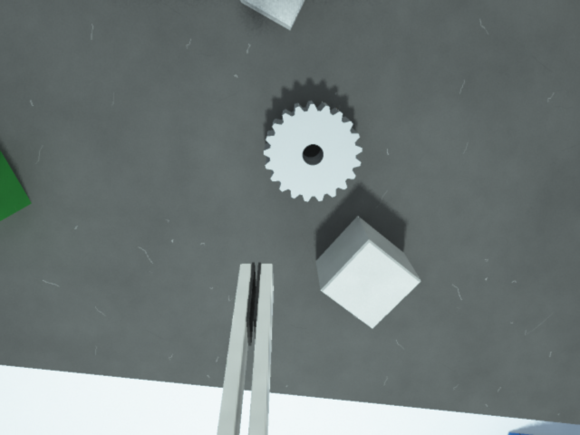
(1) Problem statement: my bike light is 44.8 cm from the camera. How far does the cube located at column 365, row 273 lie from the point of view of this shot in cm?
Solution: 25.5
